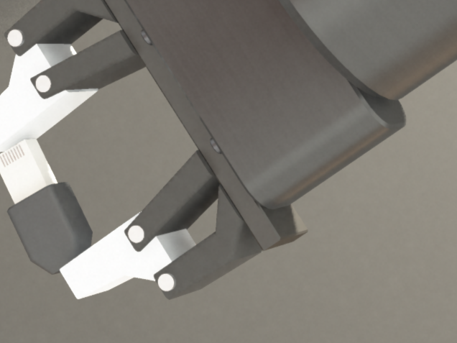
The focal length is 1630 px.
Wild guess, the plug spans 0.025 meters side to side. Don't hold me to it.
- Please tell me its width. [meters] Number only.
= 0.019
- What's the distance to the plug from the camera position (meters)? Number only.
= 0.449
